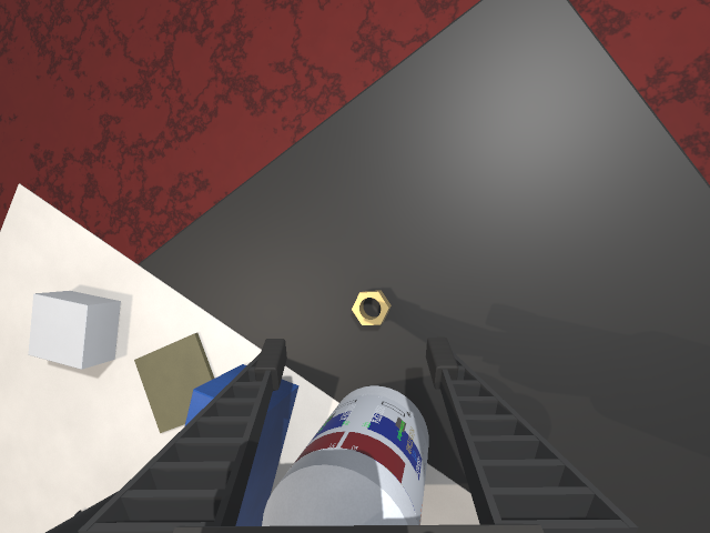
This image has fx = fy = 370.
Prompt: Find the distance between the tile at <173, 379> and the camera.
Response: About 25.5 cm

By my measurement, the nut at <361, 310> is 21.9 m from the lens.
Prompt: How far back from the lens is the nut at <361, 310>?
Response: That 21.9 m doesn't fit this picture. I'd estimate 21.9 cm.

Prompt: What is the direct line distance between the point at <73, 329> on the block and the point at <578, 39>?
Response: About 35.2 cm

